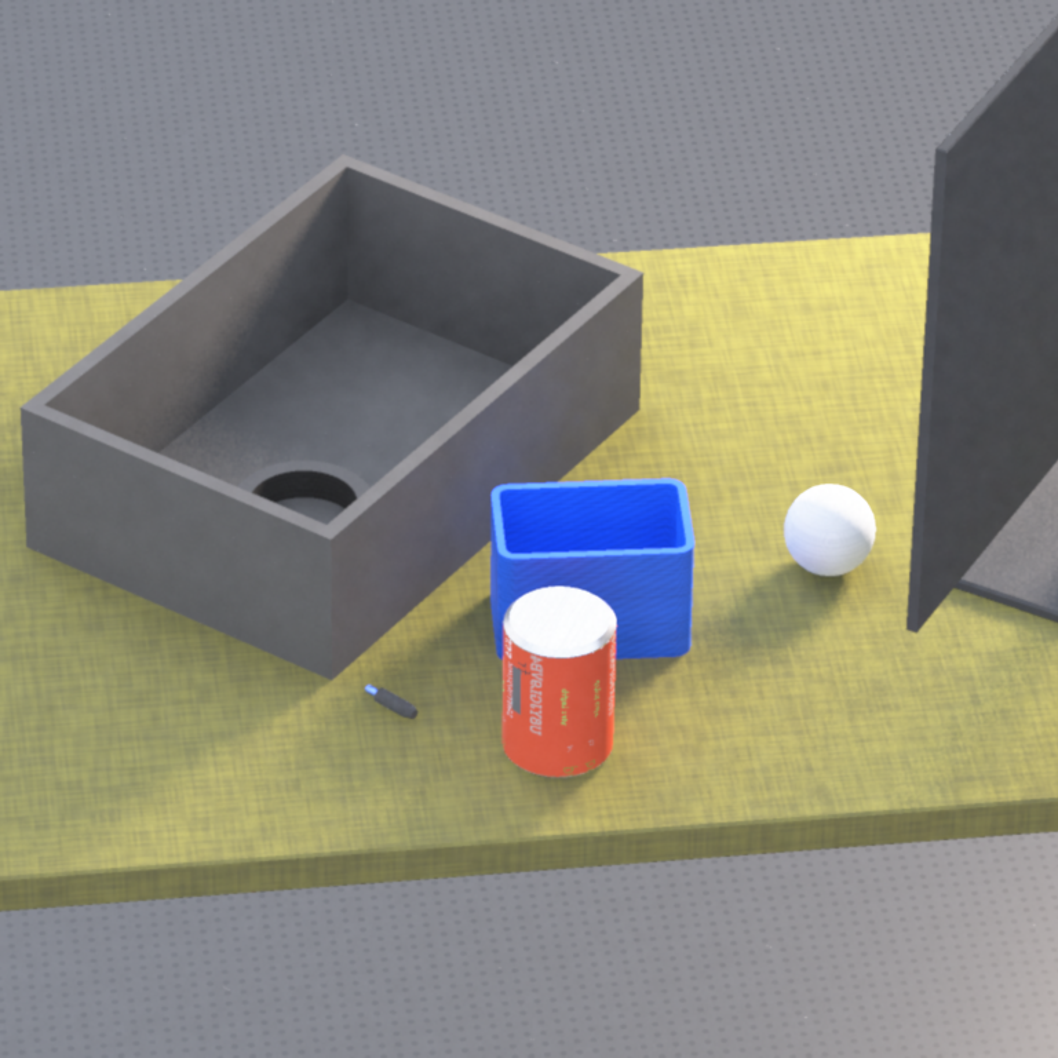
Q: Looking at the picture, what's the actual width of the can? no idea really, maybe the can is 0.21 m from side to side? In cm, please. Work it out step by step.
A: Depth ≈ 417.1 cm
Edges: (503, 682), (613, 682)
Span in pixels = 613 - 503 = 110 px
Focal length ≈ 6320 px
Actual span = depth × span in pixels / focal length = 417.1 × 110 / 6320 = 7.3 cm
